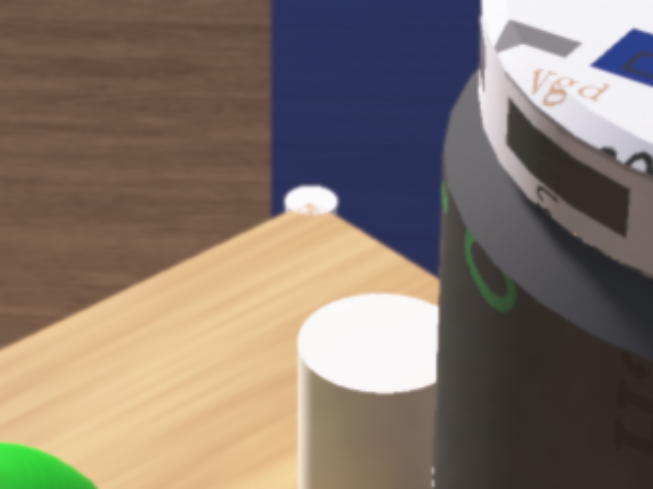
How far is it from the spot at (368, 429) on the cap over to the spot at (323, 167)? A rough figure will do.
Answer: 201 cm.
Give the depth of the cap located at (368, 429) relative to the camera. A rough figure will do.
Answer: 44 cm.
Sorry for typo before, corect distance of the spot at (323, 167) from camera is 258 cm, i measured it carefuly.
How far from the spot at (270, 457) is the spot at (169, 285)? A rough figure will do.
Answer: 5 cm.
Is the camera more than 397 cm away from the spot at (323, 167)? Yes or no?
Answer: No.
